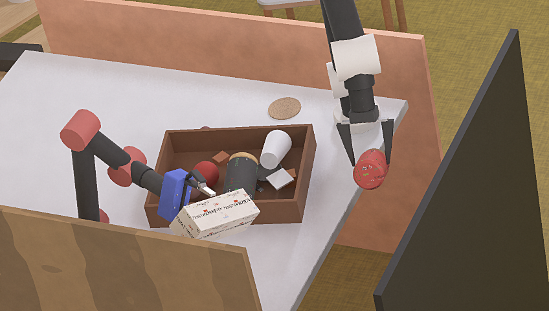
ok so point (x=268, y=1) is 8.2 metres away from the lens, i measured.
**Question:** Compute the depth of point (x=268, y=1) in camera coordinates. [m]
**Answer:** 8.2 metres

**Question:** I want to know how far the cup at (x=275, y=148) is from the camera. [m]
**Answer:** about 6.63 metres

